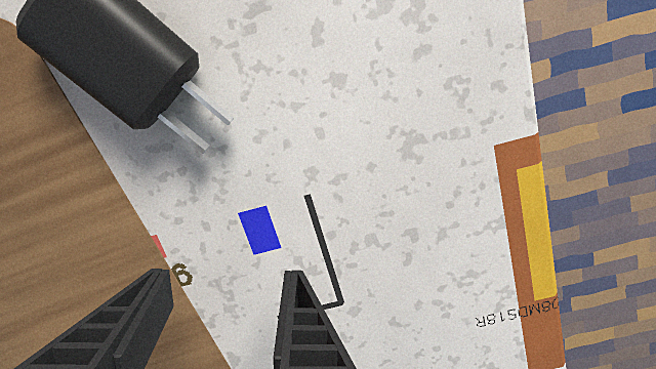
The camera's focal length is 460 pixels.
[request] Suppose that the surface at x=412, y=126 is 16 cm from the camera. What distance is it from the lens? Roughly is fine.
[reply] 16 cm.
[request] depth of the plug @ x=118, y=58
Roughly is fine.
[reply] 13 cm.
